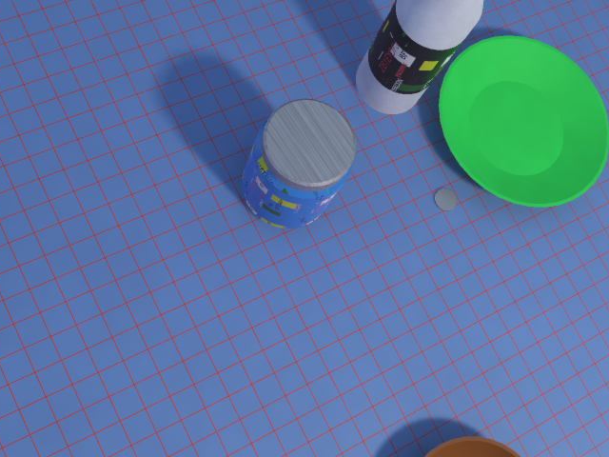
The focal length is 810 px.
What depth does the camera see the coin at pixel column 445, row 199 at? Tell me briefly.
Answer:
About 27.1 inches.
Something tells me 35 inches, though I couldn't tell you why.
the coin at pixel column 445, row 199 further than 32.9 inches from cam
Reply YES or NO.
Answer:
NO
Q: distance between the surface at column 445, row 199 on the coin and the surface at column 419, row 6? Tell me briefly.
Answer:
I'd say 7.2 inches.
